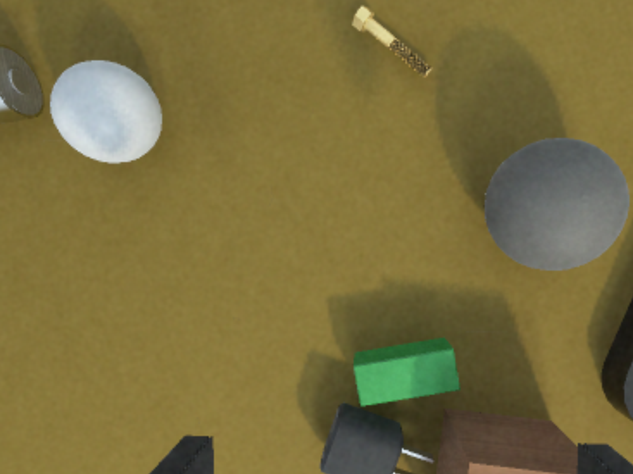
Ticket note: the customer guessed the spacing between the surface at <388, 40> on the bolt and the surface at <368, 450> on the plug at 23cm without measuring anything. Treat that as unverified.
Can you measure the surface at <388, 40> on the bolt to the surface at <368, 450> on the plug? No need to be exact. about 19cm
